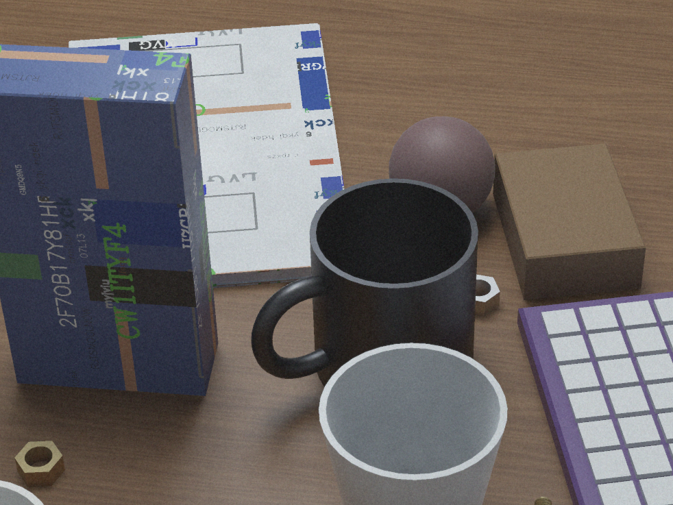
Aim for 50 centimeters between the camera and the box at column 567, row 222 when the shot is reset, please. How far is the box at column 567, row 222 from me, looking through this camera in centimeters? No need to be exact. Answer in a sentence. It's 91 centimeters away.
